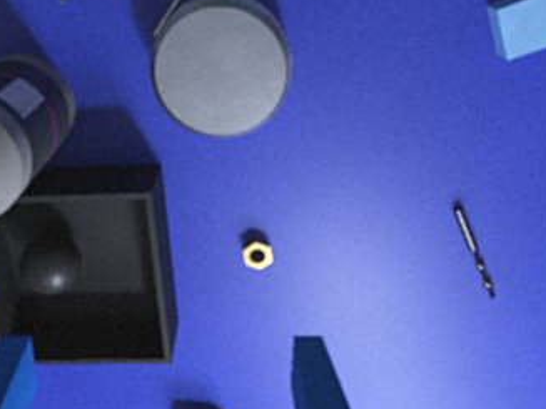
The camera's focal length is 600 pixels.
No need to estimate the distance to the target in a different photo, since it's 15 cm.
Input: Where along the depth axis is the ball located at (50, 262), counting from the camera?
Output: 39.6 cm
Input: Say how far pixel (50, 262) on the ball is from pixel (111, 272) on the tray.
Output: 5.9 cm
